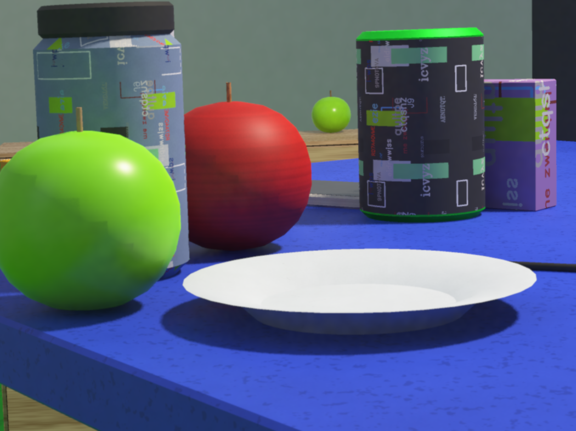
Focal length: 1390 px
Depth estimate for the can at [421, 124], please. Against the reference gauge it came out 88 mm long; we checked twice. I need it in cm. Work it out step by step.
Physical size ≈ 8.8 cm, as given
Endpoints: (419, 29), (423, 222)
Size in the image = sqrt((423 - 419)^2 + (222 - 29)^2) = 193 px
Distance = focal length * physical size / size in the image = 1390 * 8.8 / 193 = 63.4 cm
